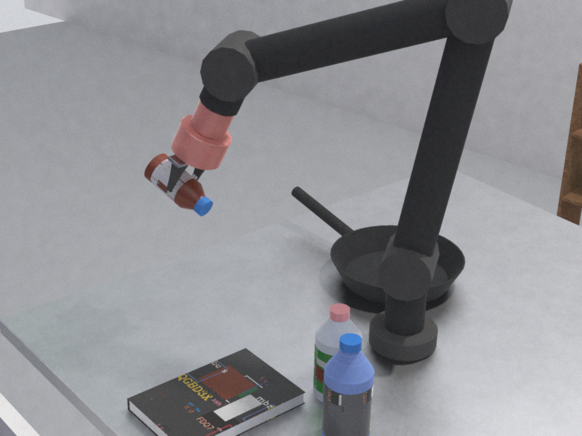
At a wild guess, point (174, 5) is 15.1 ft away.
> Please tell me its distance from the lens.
18.1 ft
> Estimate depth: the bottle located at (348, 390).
4.6 ft
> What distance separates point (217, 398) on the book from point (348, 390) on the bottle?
0.7 ft
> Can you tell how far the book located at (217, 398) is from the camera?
5 ft
